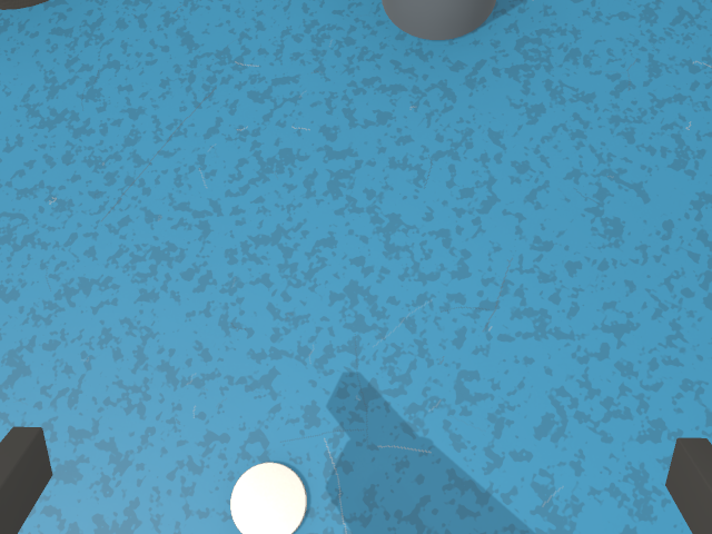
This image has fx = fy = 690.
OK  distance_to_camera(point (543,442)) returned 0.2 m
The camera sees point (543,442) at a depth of 0.2 m.
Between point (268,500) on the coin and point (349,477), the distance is 0.024 m.
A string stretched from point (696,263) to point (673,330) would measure 0.024 m.
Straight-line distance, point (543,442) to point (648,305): 0.053 m.
